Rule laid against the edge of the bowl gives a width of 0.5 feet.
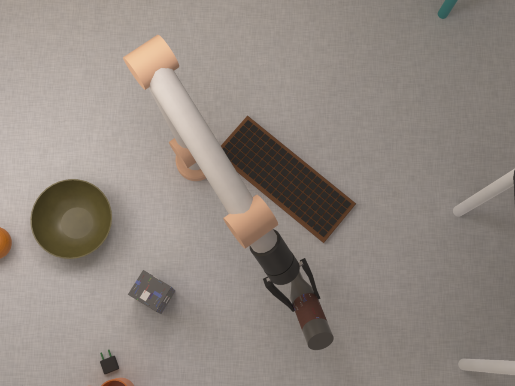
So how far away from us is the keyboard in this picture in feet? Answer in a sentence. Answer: The range from the camera to the keyboard is 4.9 feet.
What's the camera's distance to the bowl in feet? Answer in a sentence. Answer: Seen from the camera, the bowl lies at a depth of 4.9 feet.
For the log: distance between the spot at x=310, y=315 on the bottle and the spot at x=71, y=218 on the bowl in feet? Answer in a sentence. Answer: Taking depth into account, the spot at x=310, y=315 on the bottle and the spot at x=71, y=218 on the bowl are 1.7 feet apart.
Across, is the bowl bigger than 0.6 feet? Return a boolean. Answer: False
